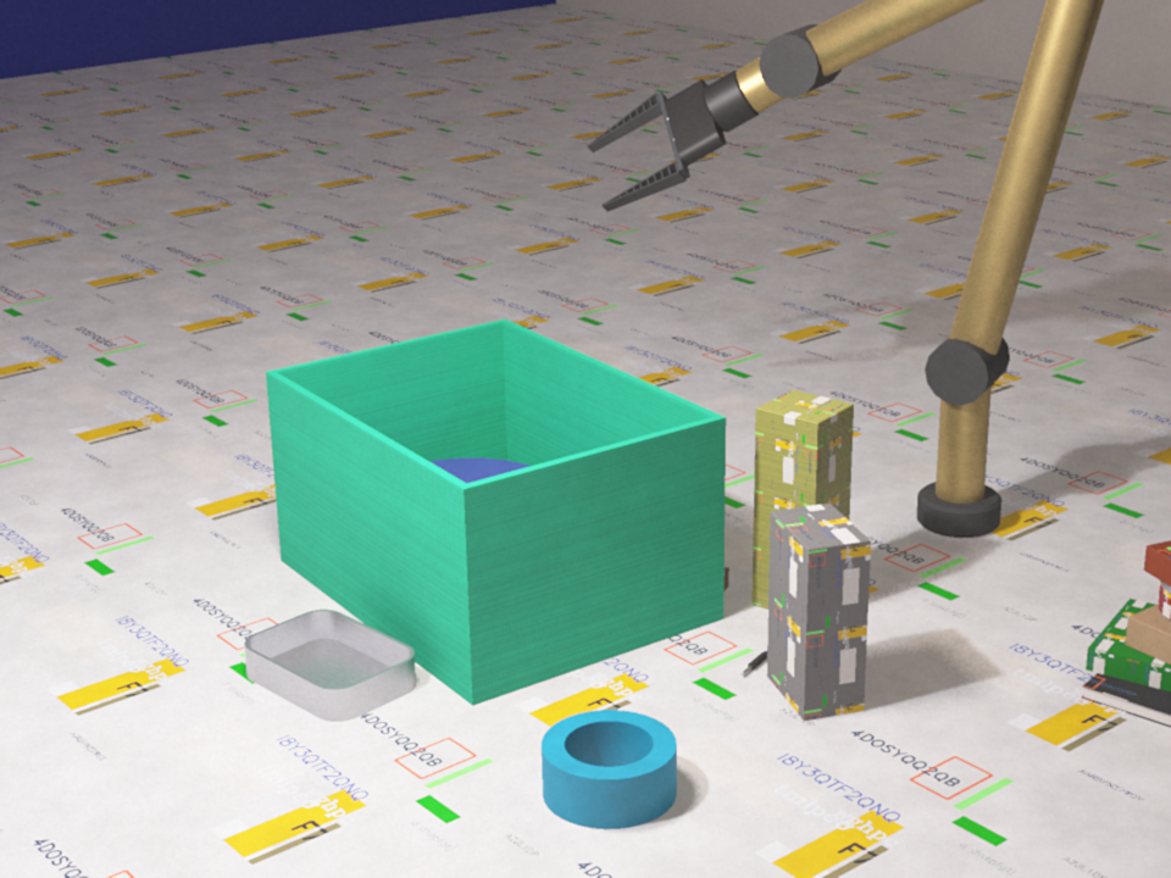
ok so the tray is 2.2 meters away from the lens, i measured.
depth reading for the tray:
2.2 meters
